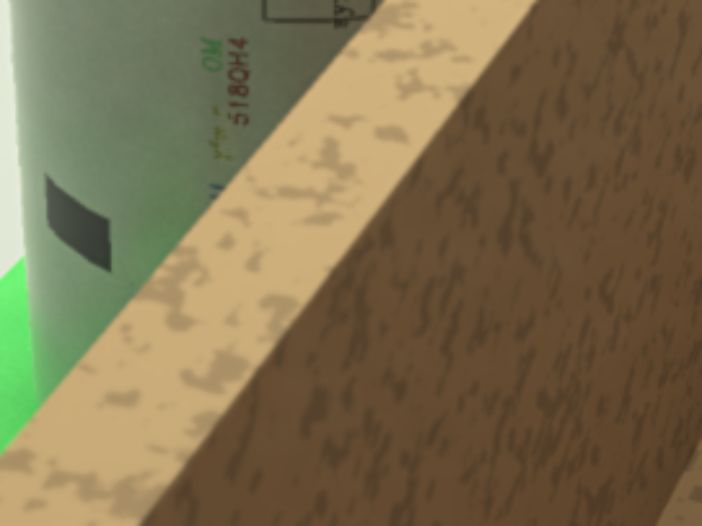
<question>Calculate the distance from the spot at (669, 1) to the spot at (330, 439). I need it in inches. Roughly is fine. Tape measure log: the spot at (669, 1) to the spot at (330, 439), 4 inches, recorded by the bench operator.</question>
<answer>4</answer>
